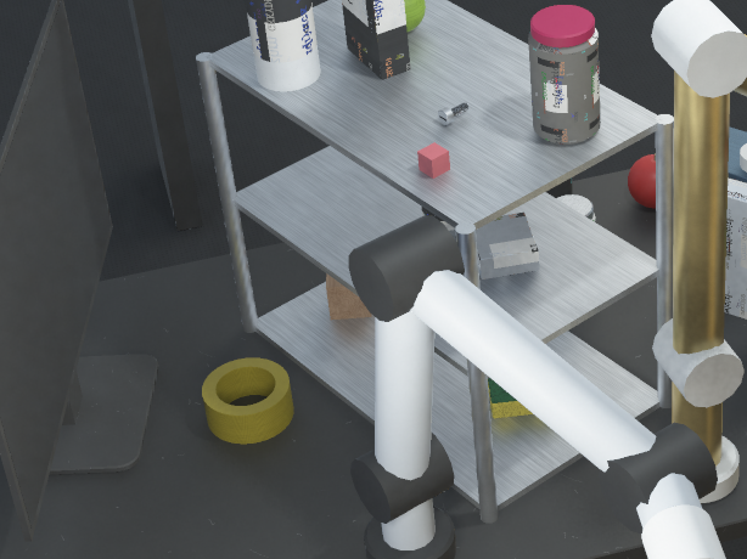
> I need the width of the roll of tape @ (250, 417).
0.11 metres
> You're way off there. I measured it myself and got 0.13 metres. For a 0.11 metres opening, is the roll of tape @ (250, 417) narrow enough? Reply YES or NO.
NO
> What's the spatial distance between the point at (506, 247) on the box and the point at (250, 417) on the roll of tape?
0.47 metres
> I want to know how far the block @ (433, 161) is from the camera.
2.56 metres
